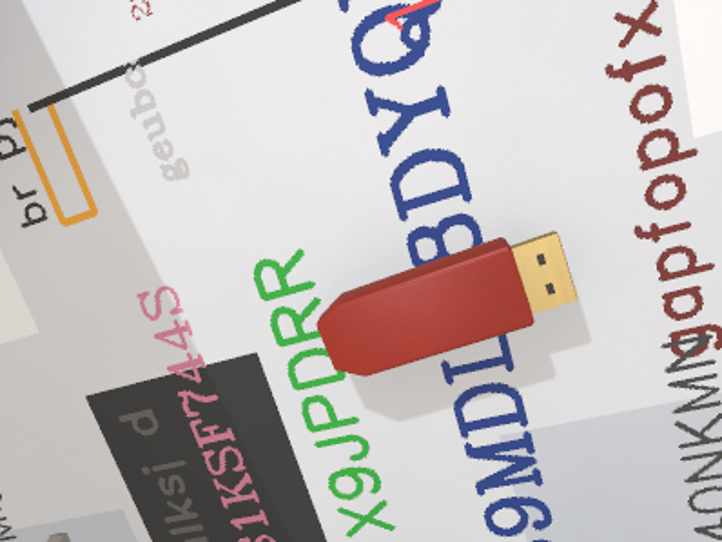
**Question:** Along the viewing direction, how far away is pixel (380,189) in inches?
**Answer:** 5 in

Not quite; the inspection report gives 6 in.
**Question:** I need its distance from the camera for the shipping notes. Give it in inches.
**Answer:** 6 in

